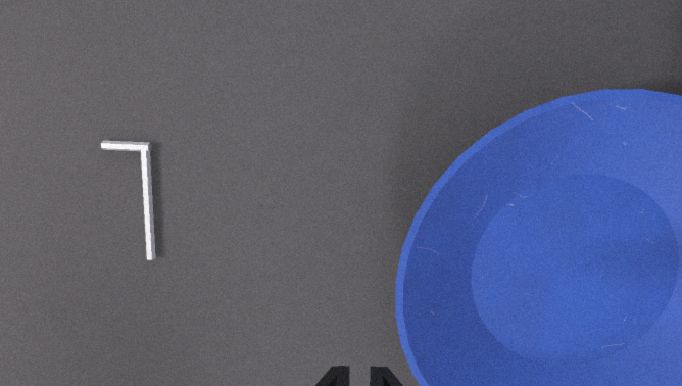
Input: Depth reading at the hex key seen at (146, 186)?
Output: 19.7 centimetres
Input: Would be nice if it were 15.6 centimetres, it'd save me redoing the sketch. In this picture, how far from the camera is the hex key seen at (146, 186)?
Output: 19.7 centimetres
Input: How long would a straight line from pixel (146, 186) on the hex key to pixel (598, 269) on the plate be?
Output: 19.3 centimetres
